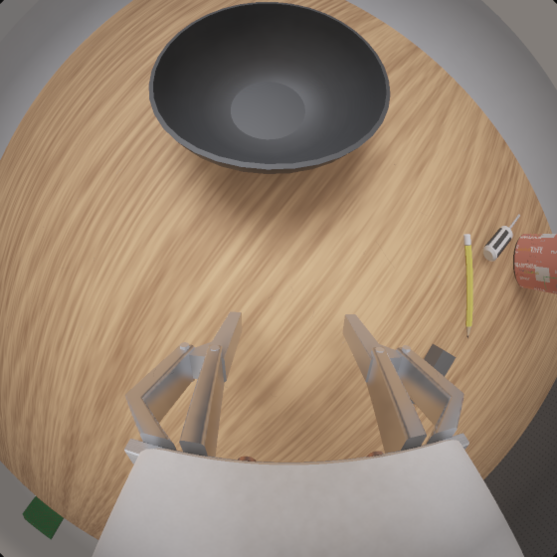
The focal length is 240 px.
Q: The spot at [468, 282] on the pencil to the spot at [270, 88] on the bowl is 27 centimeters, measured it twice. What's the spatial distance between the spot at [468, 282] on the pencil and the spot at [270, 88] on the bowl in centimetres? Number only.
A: 27
